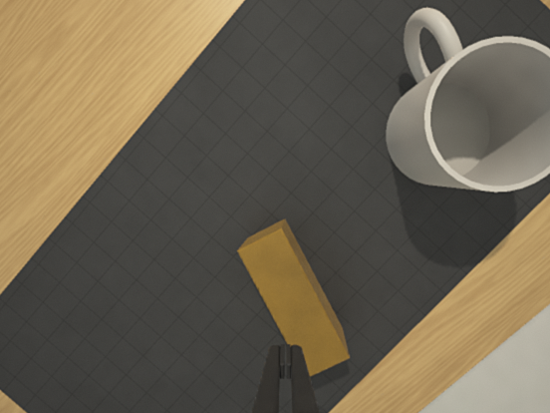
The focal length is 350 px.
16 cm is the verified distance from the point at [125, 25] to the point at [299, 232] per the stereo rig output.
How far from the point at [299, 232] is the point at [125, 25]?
16 cm
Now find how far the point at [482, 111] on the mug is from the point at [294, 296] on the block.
Around 14.8 cm
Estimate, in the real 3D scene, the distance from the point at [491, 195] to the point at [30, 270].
Around 28.8 cm
